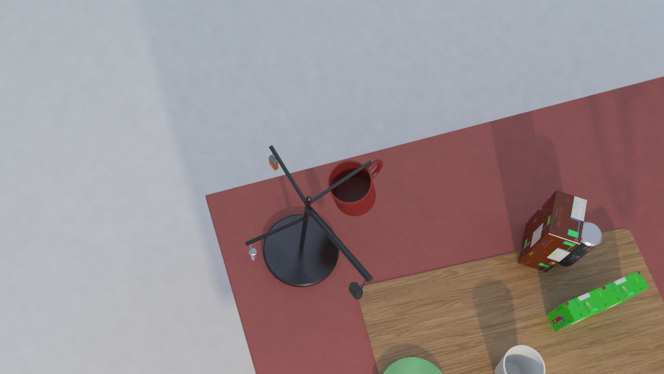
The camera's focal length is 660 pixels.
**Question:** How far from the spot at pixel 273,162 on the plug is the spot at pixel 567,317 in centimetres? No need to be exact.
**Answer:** 65

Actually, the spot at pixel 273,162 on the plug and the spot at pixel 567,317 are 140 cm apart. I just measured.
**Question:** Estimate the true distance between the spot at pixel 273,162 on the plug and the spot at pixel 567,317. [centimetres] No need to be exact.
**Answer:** 140

